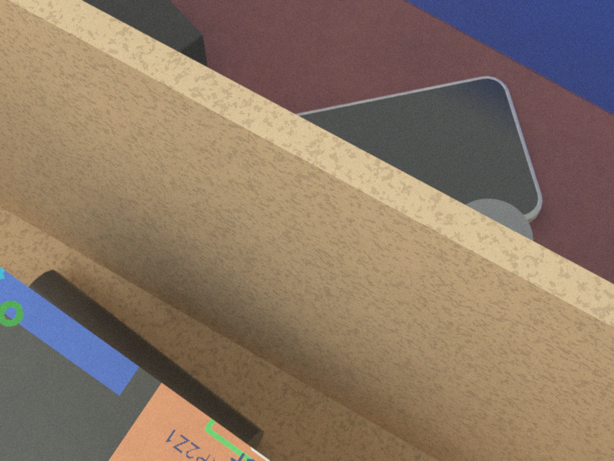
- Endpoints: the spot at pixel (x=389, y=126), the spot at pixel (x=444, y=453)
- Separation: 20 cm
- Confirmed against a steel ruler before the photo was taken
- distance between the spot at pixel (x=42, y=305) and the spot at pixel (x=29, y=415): 4.3 cm
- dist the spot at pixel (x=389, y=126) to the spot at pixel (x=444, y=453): 20 cm
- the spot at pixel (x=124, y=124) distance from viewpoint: 54.7 cm
